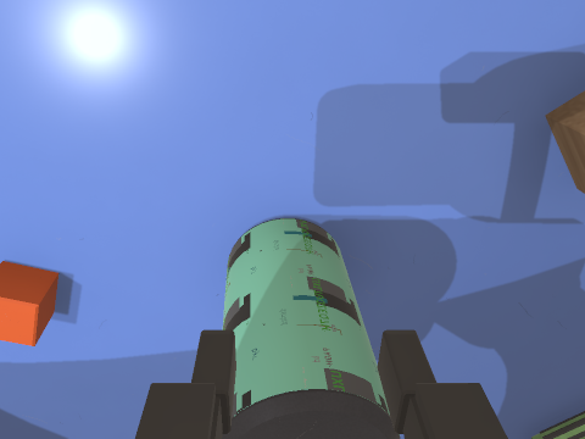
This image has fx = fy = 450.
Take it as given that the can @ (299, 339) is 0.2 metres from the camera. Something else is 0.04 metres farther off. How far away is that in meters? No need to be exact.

0.24 metres

